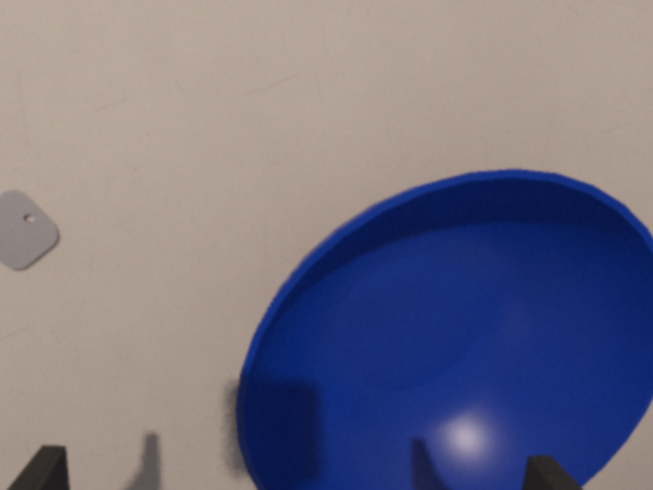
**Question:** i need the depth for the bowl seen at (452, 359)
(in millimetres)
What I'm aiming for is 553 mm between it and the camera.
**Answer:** 267

